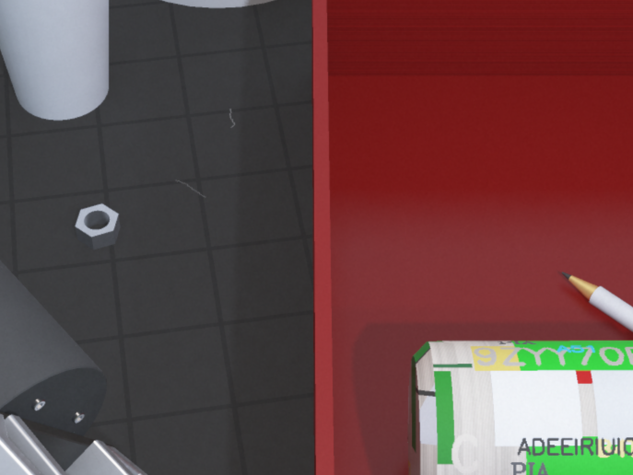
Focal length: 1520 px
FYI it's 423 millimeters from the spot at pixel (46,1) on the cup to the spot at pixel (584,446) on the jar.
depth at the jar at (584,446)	718 millimeters
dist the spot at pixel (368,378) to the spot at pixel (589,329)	135 millimeters
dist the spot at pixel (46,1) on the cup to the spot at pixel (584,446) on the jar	423 millimeters
